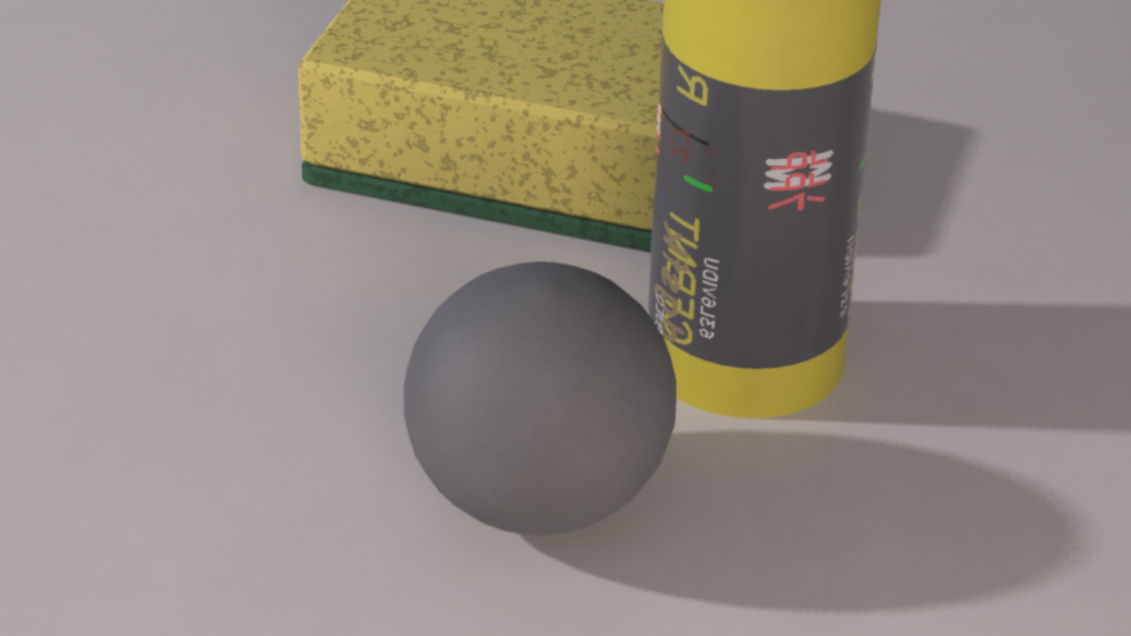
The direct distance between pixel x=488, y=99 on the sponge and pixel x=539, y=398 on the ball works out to 5.6 inches.
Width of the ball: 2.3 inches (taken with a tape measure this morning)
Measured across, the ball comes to 2.3 inches.
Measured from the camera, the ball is 23.1 inches away.
